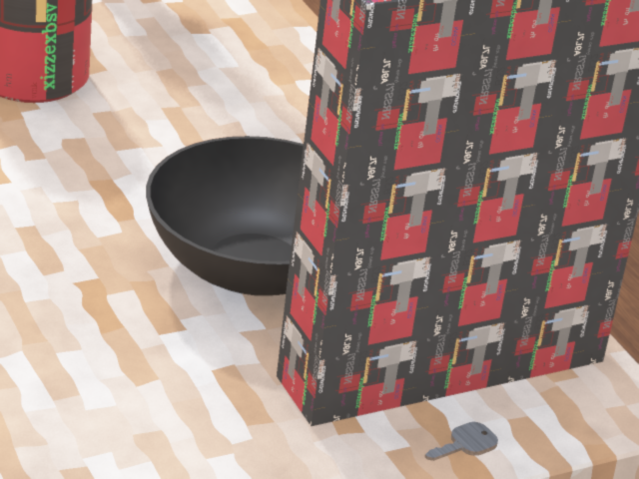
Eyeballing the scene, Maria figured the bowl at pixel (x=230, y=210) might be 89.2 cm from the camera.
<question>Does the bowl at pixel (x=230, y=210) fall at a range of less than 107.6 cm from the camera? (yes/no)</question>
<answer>No.</answer>
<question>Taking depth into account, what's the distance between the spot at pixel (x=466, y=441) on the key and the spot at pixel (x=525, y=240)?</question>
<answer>12.7 cm.</answer>
